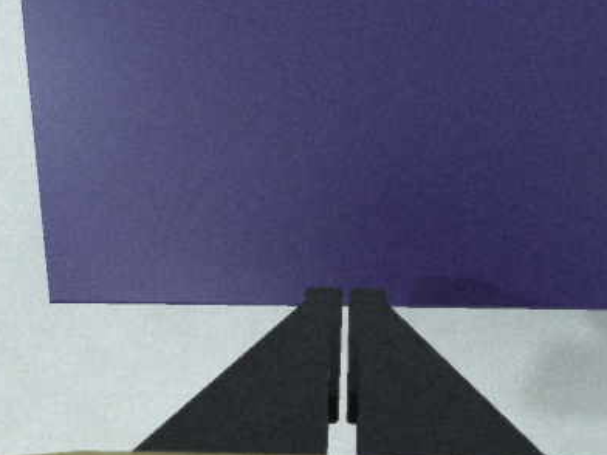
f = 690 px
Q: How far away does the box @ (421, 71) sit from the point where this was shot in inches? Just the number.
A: 5
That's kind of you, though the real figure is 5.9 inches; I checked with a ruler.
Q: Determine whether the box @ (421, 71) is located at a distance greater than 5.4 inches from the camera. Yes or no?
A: yes
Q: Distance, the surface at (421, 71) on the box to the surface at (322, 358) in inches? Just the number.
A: 2.7
